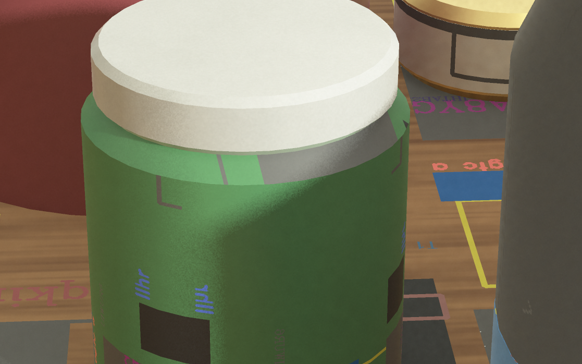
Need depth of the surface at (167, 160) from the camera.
41.8 centimeters
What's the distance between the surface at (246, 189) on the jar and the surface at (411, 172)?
19.8 centimeters
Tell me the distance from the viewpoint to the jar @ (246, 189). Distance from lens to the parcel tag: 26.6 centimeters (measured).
41.3 centimeters
